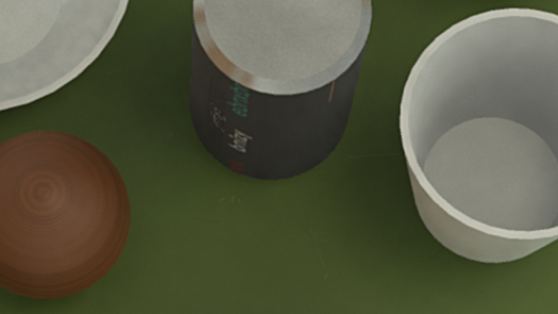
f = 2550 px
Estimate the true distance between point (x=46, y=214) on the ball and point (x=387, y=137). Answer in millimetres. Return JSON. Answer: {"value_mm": 161}
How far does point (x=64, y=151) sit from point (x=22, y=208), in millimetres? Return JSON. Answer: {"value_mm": 29}
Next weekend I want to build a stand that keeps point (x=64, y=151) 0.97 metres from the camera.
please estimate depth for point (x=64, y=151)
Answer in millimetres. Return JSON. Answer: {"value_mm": 987}
